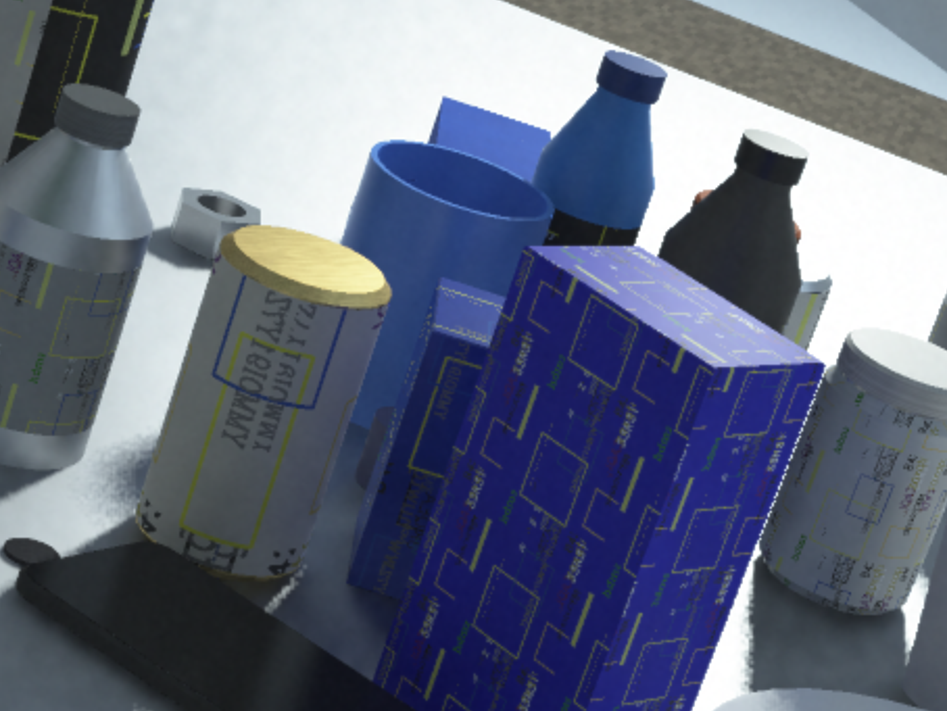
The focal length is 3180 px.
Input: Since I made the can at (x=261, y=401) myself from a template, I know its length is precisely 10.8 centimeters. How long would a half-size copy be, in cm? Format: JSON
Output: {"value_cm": 5.4}
